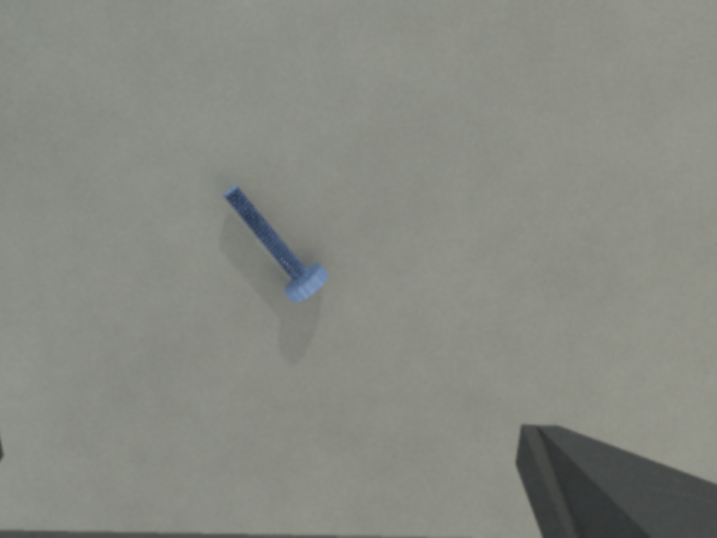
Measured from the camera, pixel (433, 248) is 9 in away.
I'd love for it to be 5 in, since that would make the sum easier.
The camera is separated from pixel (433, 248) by 9 in.
